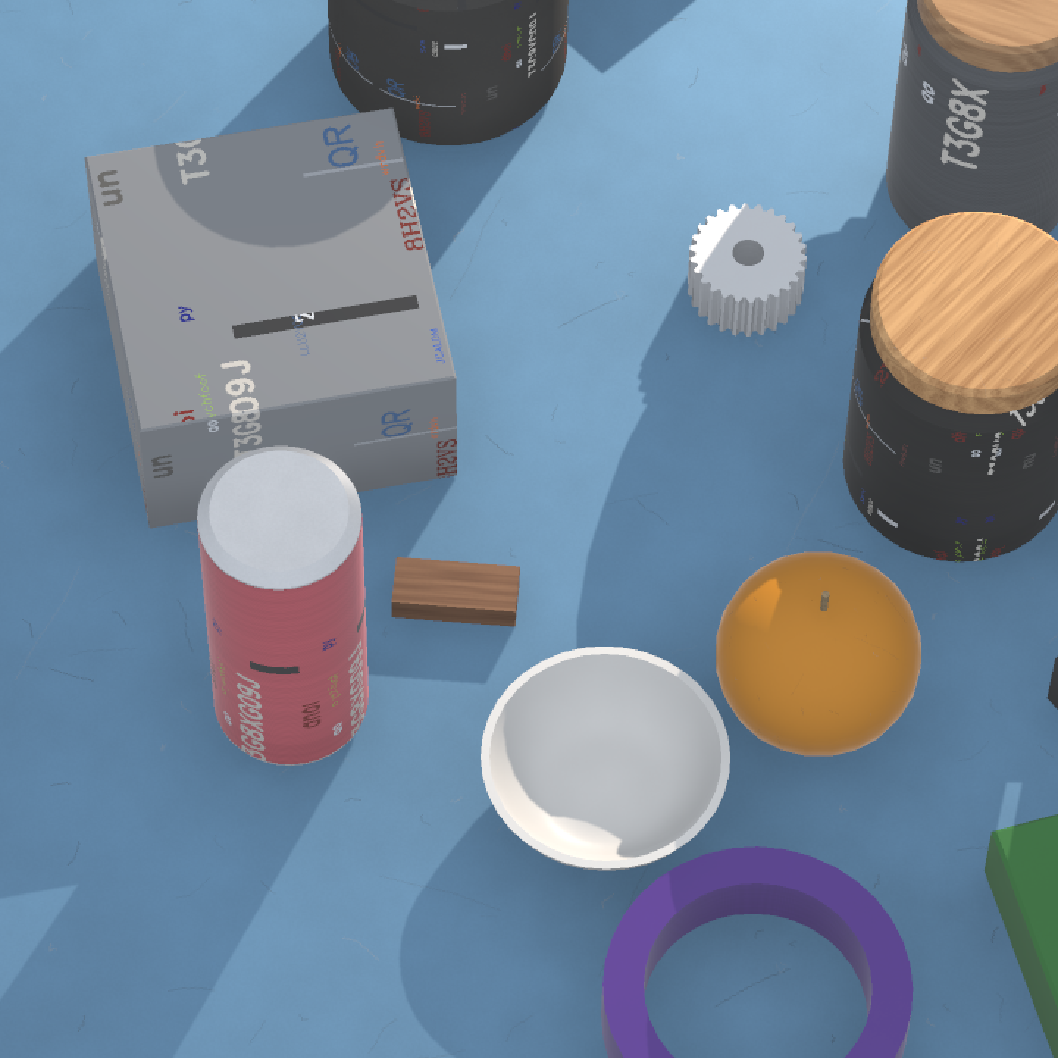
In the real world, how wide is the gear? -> 4 cm
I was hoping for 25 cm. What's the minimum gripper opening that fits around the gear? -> 4 cm
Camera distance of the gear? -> 190 cm
